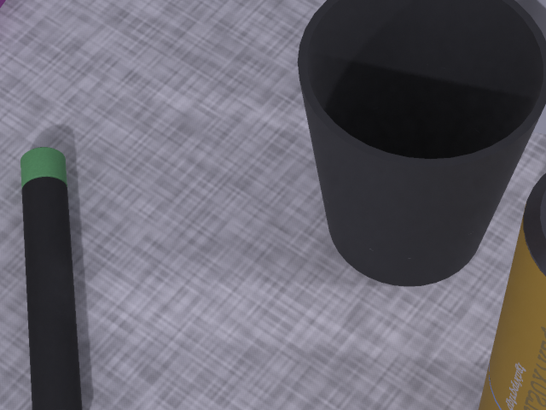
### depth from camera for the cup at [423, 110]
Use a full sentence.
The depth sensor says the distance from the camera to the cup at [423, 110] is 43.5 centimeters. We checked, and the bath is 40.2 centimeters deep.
Measured from the camera, the cup at [423, 110] is 43.5 centimeters away.

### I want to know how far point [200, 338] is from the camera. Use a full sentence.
Point [200, 338] is at a depth of 42 centimeters.

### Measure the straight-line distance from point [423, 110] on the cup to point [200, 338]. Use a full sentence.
The Euclidean distance from point [423, 110] on the cup to point [200, 338] measures 8.6 centimeters.

